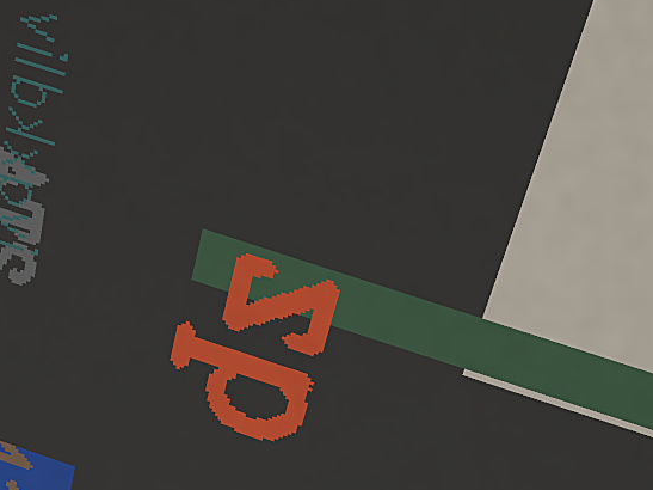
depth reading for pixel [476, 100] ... 10.4 cm
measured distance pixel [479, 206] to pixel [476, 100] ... 0.7 cm
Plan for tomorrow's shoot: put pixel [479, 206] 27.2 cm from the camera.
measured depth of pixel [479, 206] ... 10.8 cm
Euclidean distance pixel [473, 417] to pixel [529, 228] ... 1.6 cm
